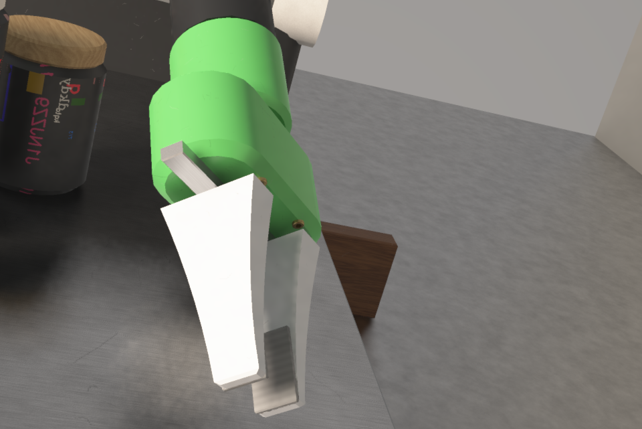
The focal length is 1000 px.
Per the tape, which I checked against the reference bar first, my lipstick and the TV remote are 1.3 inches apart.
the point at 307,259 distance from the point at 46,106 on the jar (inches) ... 12.9
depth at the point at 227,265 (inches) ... 13.9
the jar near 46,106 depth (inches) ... 25.9
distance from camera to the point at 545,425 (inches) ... 93.1
